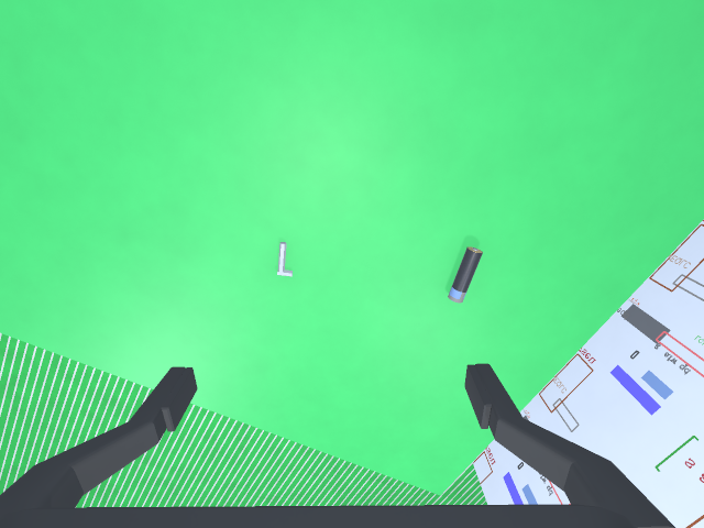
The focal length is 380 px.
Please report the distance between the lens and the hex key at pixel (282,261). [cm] 42.9 centimetres.
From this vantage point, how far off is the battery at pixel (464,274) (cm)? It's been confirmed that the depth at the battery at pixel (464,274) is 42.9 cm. 42.9 centimetres.
